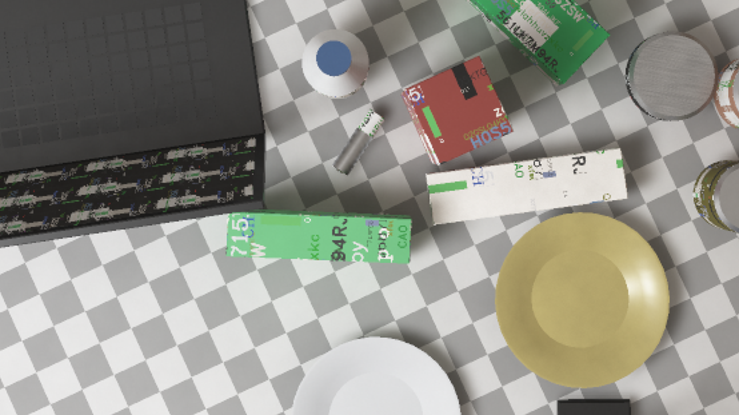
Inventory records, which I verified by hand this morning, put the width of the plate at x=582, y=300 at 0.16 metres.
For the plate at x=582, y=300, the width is 0.16 metres.
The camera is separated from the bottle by 1.64 metres.
